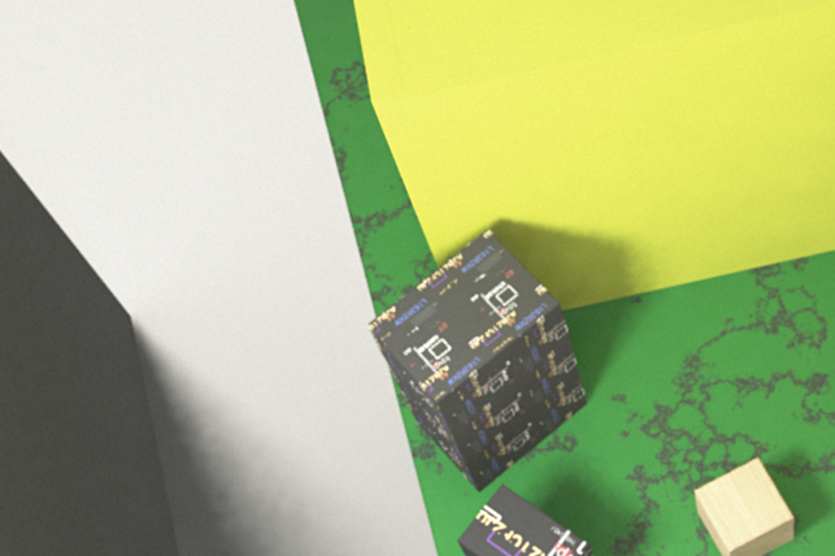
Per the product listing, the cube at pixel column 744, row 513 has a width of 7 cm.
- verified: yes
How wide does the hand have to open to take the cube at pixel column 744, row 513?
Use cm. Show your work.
Actual span = 7.0 cm (given)
There's nothing to calculate: the width is 7.0 cm.
